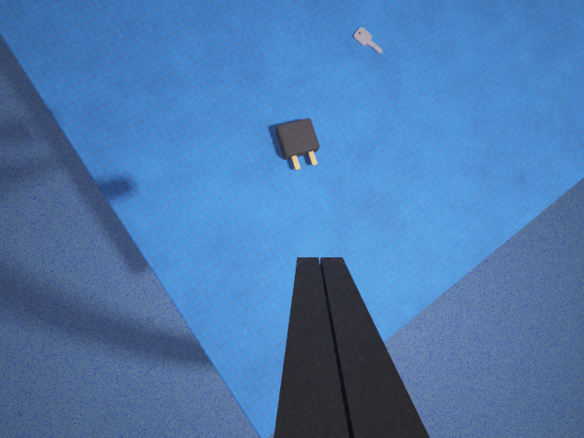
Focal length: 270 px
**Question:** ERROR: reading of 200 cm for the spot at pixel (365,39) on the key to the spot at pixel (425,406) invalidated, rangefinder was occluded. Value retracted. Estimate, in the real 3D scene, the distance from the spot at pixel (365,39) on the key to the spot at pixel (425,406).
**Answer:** 146.5 cm

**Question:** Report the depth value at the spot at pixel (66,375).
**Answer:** 100.1 cm

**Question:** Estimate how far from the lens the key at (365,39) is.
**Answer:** 36.8 cm

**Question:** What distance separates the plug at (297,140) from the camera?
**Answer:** 31.9 cm

